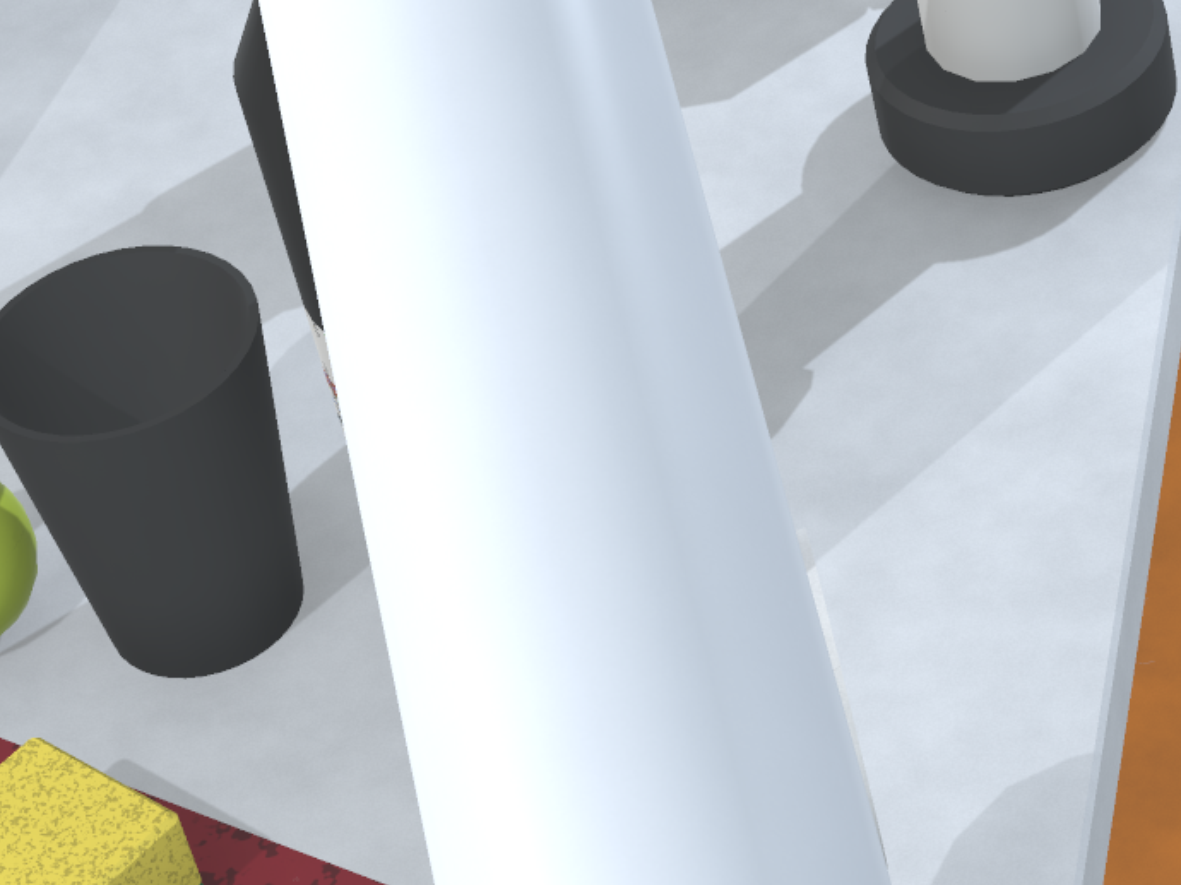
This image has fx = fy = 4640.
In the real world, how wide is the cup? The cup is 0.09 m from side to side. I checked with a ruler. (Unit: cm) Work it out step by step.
Real size = 9.0 cm (as stated)
There's nothing to calculate: the width is 9.0 cm.
